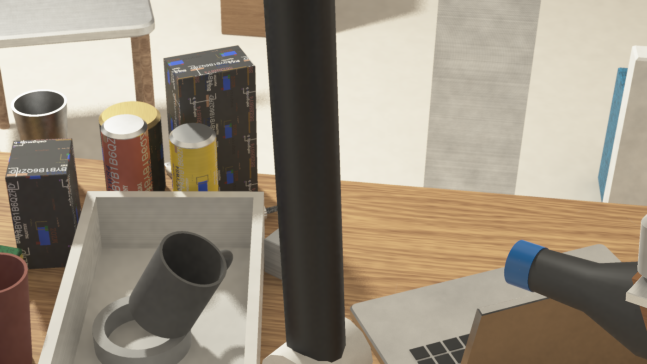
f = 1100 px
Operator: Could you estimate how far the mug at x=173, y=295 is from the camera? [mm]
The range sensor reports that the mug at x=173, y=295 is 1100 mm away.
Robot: 1100 mm.
